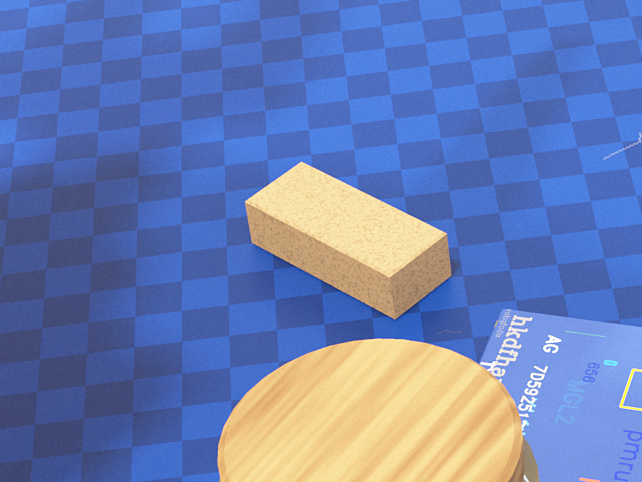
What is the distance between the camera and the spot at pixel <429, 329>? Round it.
Approx. 76 centimetres
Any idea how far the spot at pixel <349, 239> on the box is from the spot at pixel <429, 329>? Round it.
Approx. 4 centimetres
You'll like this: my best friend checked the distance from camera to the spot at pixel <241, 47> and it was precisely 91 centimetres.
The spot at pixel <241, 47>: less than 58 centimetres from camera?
No
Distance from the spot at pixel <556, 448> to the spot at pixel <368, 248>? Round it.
Approx. 13 centimetres
